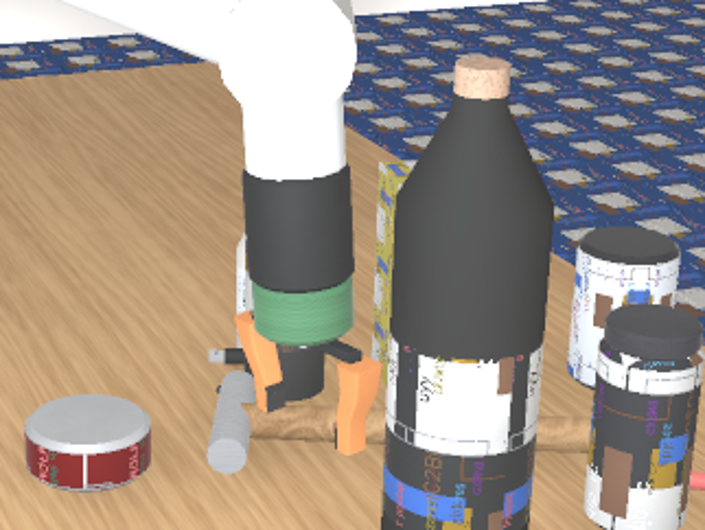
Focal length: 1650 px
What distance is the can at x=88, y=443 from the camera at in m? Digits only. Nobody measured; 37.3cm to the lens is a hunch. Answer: 1.063
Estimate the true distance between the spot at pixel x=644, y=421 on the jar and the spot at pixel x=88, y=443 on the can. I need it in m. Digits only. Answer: 0.352
